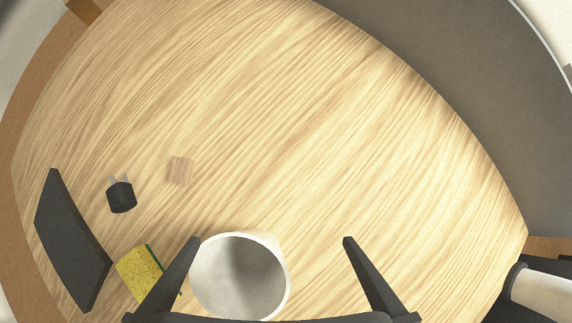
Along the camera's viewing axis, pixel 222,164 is 26 cm out.
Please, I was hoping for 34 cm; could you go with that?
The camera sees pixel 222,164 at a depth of 26 cm.
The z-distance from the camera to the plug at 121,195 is 22 cm.
